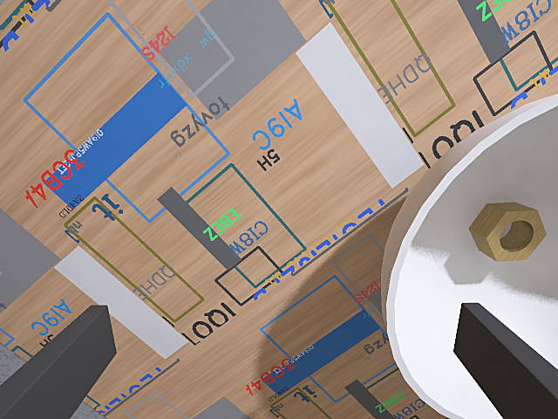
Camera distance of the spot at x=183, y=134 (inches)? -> About 5.5 in.
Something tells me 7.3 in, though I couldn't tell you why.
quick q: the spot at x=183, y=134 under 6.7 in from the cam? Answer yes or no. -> Yes.
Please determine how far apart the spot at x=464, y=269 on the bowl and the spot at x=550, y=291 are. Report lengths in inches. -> About 1.8 in.
